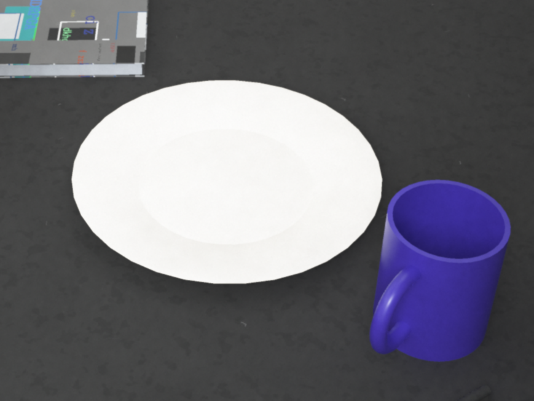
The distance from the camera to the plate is 763 mm.
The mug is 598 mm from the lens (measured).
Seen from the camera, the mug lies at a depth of 598 mm.
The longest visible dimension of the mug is 108 mm.
